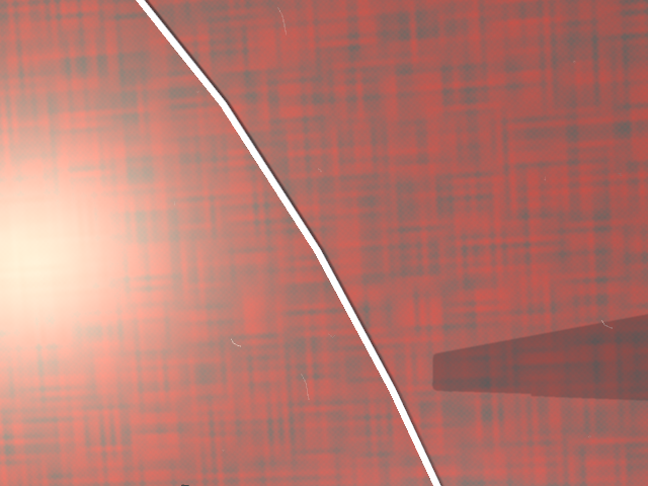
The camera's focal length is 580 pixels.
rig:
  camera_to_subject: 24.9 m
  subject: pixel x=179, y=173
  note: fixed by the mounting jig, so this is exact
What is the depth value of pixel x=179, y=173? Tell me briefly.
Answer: That 24.9 m doesn't fit this picture. I'd estimate 24.9 cm.
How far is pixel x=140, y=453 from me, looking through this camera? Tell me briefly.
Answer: Somewhere near 25.5 cm.
